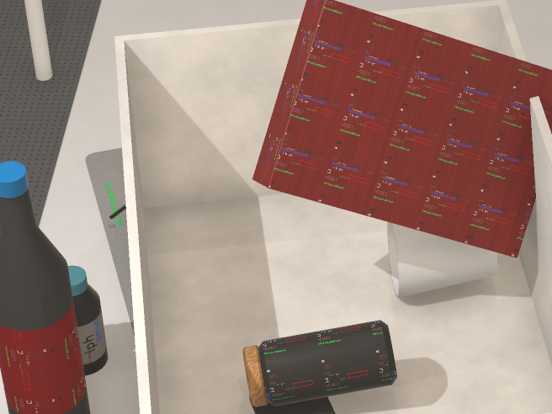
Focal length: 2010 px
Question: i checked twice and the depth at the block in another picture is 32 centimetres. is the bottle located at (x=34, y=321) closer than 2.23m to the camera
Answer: yep

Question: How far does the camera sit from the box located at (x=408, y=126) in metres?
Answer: 1.89

